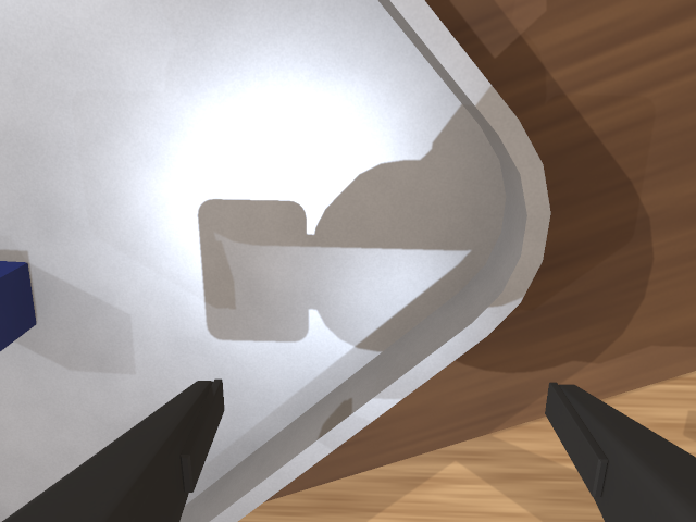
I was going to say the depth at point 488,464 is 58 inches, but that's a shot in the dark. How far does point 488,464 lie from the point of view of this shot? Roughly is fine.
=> around 8 inches
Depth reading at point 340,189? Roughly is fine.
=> around 7 inches
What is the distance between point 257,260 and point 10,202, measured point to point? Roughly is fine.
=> around 3 inches
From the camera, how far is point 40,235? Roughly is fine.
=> around 7 inches
